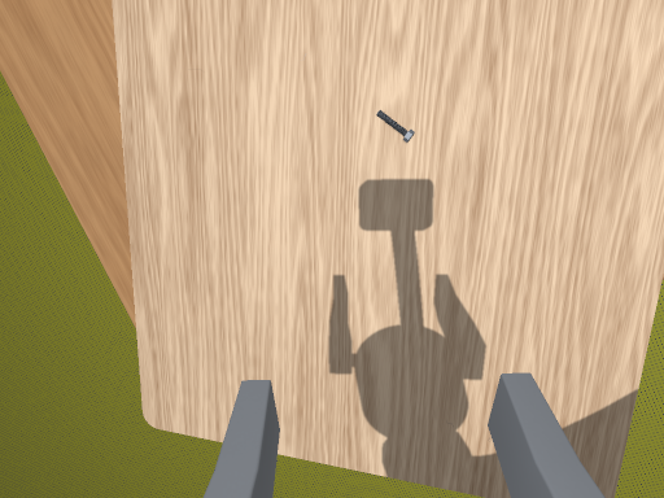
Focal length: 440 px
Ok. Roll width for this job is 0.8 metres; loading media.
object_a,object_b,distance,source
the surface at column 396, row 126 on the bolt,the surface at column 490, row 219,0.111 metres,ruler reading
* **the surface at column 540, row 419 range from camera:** 0.125 metres.
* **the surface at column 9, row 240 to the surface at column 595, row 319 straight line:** 2.225 metres.
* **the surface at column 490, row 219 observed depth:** 0.372 metres.
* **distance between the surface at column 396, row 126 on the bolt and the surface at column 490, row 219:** 0.111 metres.
